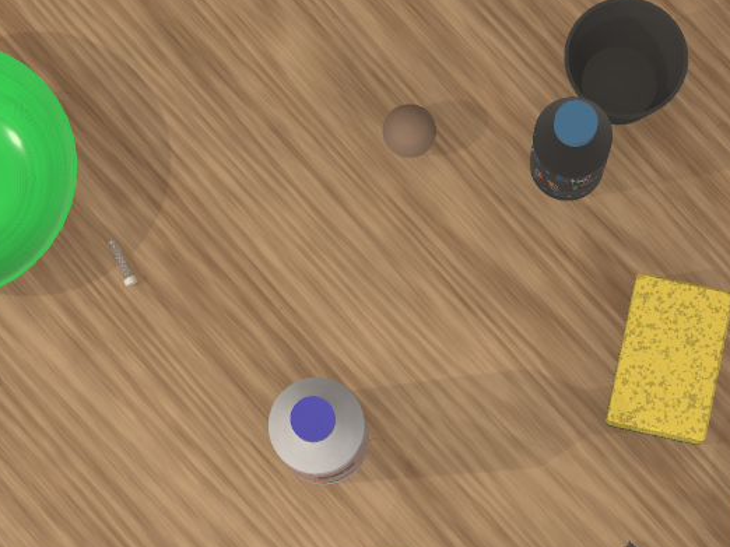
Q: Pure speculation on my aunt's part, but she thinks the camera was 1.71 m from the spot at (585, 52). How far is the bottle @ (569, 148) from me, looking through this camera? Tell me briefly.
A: 1.77 m or so.
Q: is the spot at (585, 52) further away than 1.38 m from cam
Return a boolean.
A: True
